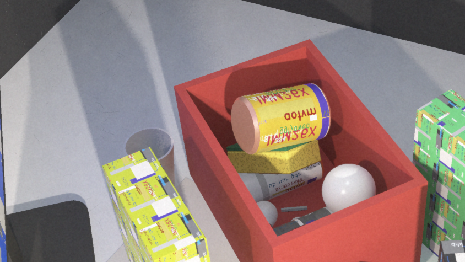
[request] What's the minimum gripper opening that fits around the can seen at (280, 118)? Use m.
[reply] 0.072 meters
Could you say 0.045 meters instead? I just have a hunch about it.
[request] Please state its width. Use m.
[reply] 0.072 meters
